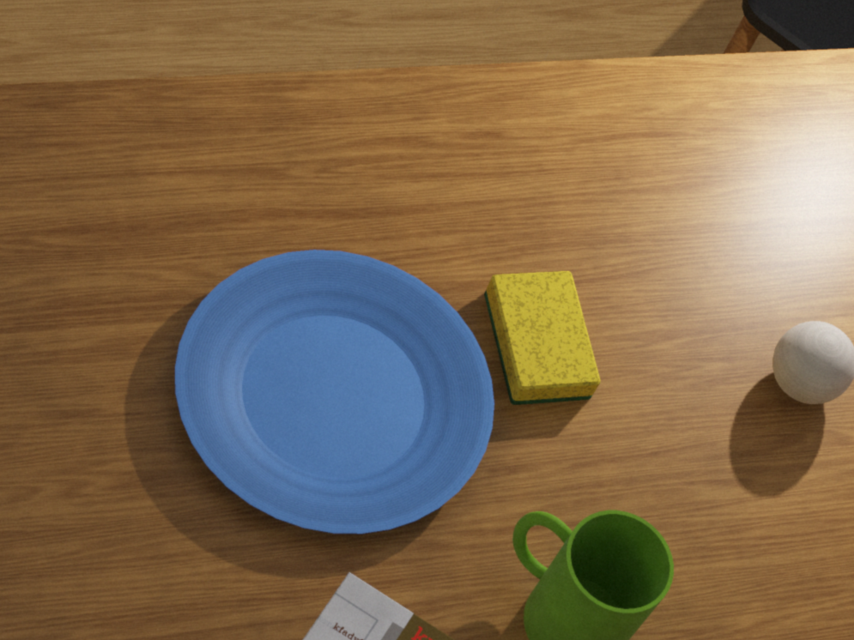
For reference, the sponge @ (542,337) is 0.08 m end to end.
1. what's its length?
0.08 m.
